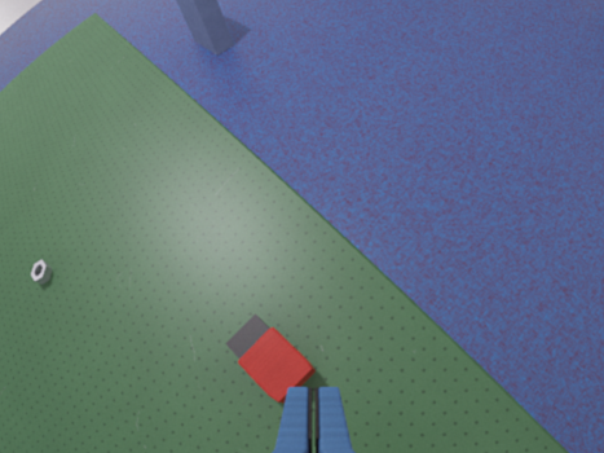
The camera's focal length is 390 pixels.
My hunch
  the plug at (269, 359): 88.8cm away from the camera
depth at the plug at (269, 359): 18.9cm
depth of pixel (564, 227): 92.5cm
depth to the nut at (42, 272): 25.5cm
